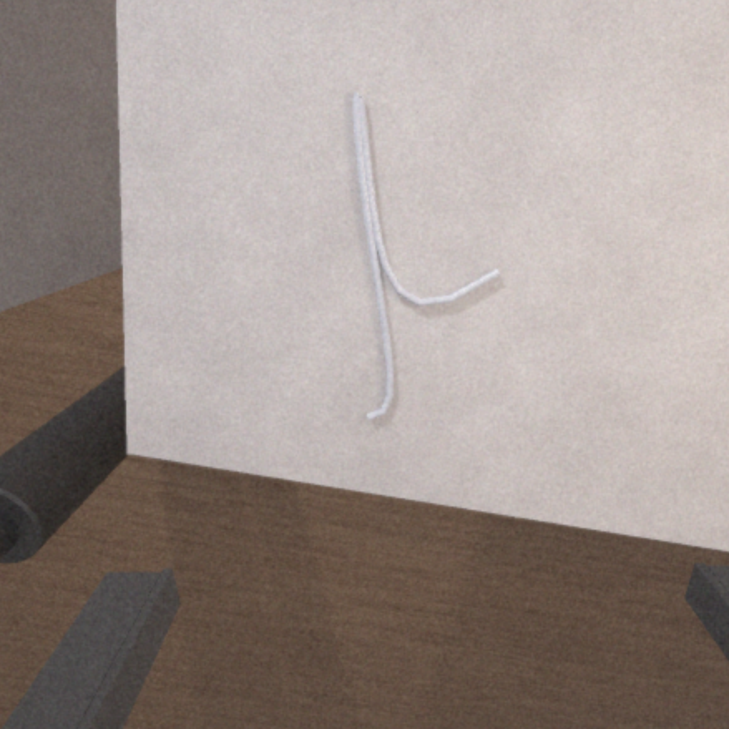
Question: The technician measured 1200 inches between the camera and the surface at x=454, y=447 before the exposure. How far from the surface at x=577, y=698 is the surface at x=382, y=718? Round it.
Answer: 25 inches

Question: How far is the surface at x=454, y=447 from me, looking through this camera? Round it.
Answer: About 17 inches, going by the photo. Is 1200 inches a typo?

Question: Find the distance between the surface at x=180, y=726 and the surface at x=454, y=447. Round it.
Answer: 73 inches

